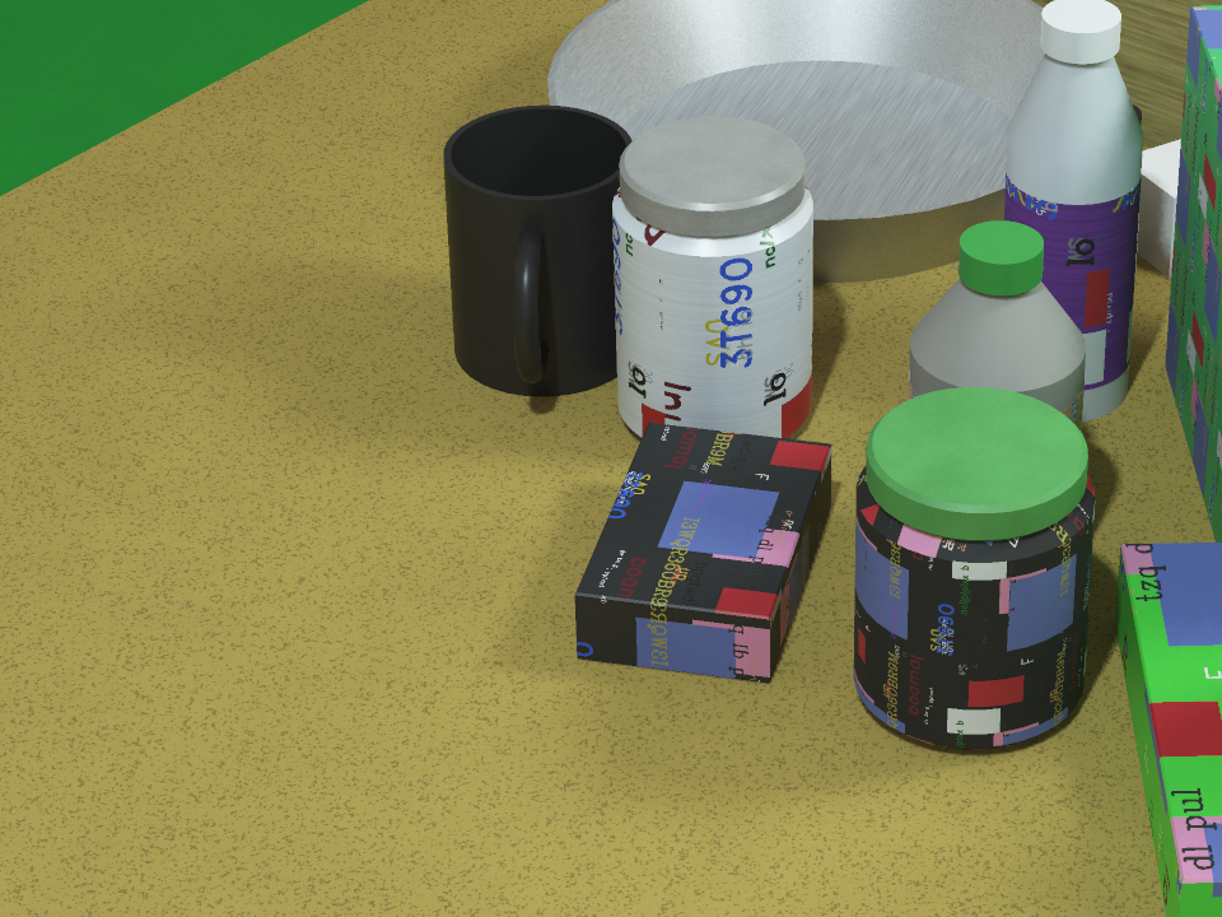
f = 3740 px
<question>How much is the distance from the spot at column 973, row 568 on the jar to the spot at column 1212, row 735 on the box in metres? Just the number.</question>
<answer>0.1</answer>
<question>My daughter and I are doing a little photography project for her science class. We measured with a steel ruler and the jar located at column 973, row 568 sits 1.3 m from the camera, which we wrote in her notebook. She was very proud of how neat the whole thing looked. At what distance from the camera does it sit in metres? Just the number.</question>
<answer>1.3</answer>
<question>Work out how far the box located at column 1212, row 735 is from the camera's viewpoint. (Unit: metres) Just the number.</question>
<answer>1.3</answer>
